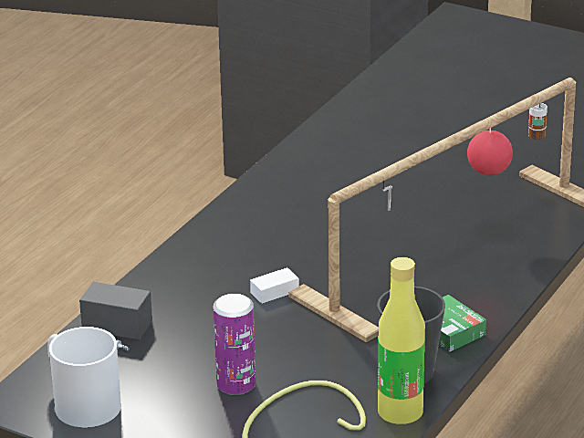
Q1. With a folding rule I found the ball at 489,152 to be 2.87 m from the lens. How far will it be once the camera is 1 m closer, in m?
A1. That comes to 1.87 m.

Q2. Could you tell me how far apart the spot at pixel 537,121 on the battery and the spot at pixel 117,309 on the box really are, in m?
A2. Straight line: 0.7 m.

